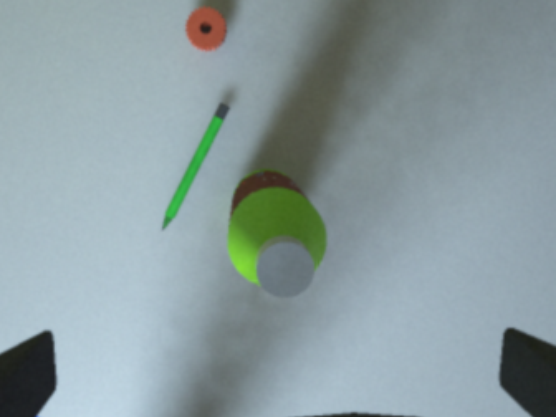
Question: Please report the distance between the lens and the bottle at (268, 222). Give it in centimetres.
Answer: 26

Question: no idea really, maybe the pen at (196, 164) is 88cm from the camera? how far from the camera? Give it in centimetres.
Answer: 39

